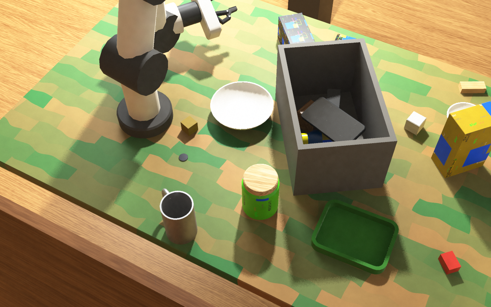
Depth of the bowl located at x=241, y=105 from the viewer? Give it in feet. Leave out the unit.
4.7
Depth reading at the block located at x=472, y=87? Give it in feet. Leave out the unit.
4.8
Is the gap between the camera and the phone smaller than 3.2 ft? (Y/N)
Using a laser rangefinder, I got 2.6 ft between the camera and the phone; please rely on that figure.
Y
